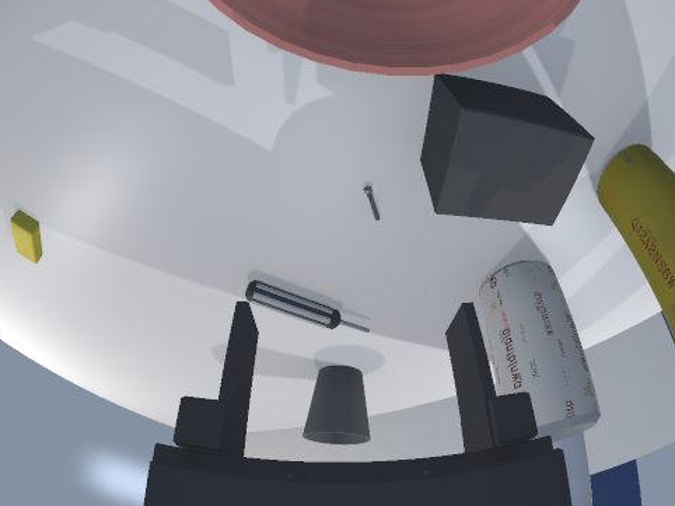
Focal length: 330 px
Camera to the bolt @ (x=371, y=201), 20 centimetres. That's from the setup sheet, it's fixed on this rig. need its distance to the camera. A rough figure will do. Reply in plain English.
The depth is 20 centimetres.
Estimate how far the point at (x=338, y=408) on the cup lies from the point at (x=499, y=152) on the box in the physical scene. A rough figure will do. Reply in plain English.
I get 32 centimetres.
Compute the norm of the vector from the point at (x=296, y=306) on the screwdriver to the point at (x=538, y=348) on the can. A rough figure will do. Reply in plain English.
19 centimetres
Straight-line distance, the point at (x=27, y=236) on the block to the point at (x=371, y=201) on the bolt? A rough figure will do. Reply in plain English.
Straight line: 33 centimetres.
